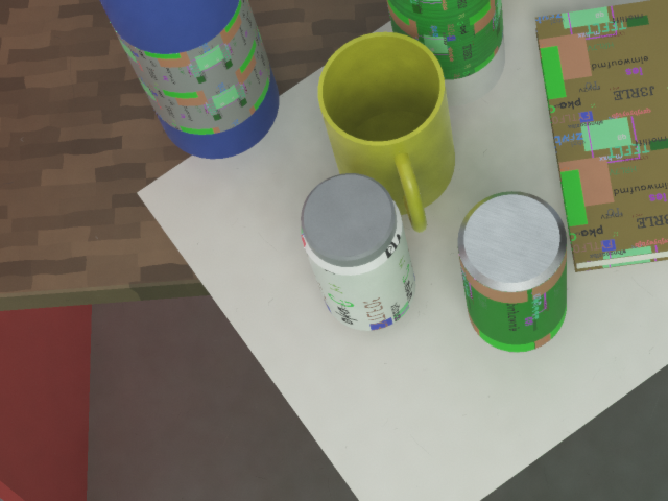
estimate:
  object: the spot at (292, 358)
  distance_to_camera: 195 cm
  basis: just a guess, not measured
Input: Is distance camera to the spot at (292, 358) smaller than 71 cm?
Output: No
